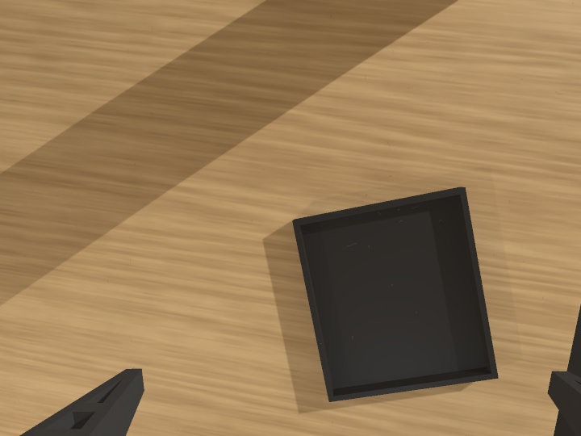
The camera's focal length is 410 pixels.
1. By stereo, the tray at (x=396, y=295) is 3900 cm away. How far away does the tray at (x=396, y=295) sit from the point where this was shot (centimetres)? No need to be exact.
I think there's been a mix-up: it looks like 38 cm, not 3900 cm.
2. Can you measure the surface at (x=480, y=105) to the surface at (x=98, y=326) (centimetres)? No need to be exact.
That's roughly 43 cm.
